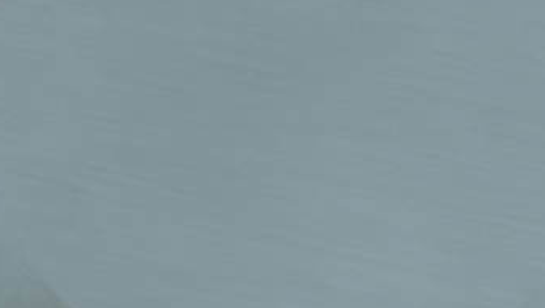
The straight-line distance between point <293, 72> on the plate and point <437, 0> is 29 mm.
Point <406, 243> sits 383 mm from the camera.
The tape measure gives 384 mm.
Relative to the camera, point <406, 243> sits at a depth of 384 mm.
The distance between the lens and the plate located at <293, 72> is 394 mm.
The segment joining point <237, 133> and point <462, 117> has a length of 39 mm.
